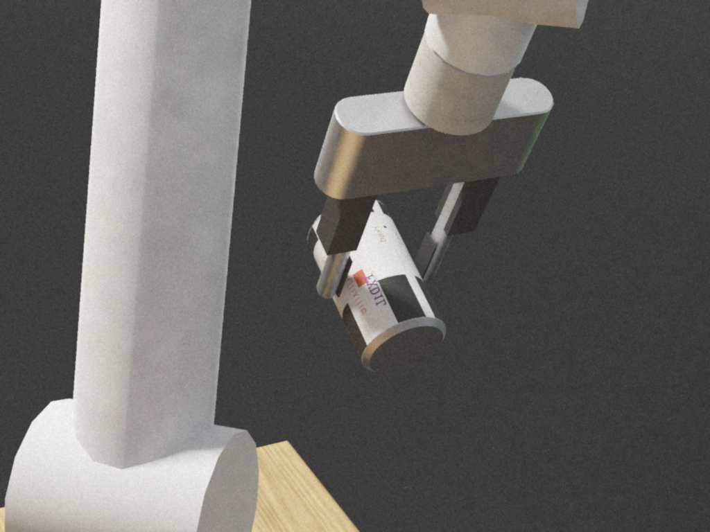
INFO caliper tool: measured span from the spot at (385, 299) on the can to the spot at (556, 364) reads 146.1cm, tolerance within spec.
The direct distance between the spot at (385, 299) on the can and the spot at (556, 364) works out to 146.1cm.
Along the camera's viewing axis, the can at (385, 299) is 97.1cm out.
